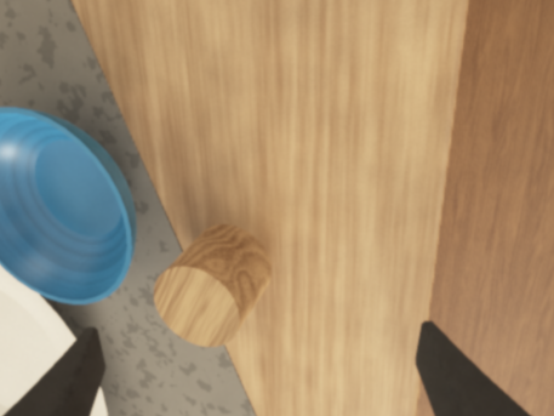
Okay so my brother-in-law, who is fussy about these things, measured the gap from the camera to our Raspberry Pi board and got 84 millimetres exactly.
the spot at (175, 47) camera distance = 263 millimetres
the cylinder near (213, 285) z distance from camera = 259 millimetres
